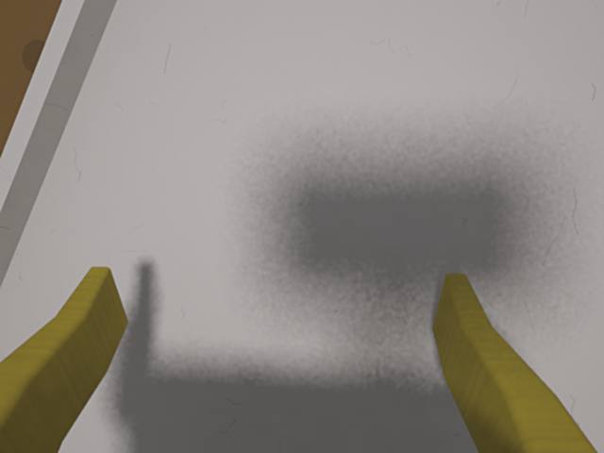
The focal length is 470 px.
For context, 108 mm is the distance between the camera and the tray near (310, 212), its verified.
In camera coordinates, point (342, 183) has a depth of 107 mm.
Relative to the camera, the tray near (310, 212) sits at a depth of 108 mm.
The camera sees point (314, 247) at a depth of 108 mm.
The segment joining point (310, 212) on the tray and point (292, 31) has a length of 41 mm.
